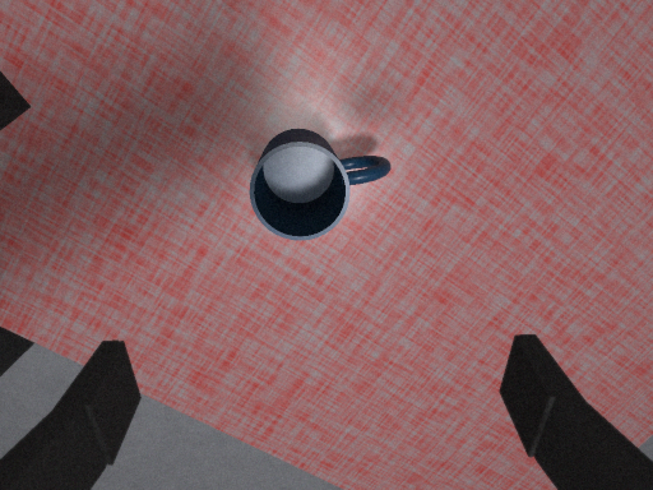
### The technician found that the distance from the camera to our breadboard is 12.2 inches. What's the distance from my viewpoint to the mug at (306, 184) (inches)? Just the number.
15.5

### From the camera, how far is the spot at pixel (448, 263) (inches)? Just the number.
17.1

